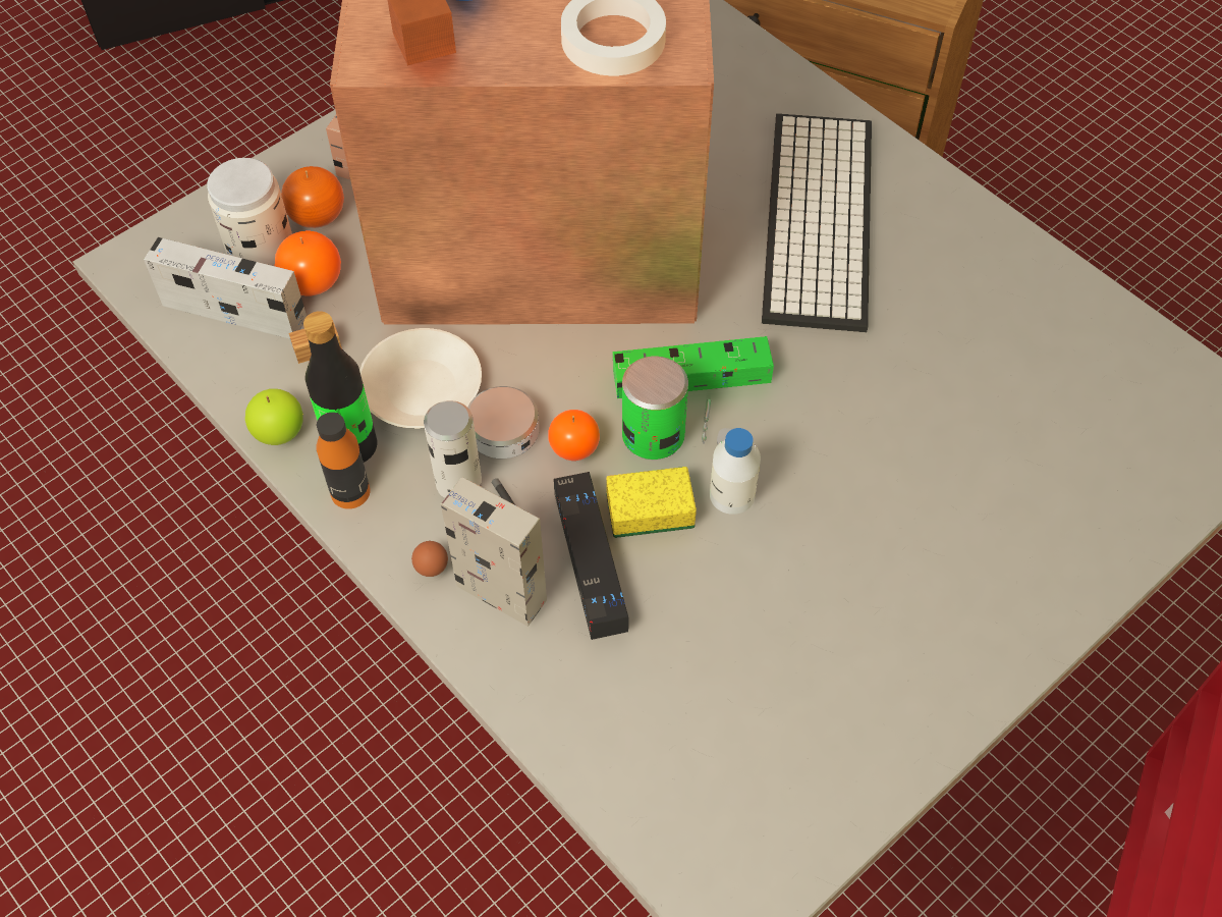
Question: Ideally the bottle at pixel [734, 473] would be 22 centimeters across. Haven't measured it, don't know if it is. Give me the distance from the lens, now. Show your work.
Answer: Real size ≈ 5.1 cm
Edges: (711, 468), (758, 473)
Apparent size = √((758 - 711)² + (473 - 468)²) = 47 px
Focal length ≈ 1460 px
Distance = focal length · real size / apparent size = 1460 · 5.1 / 47 = 158.4 cm
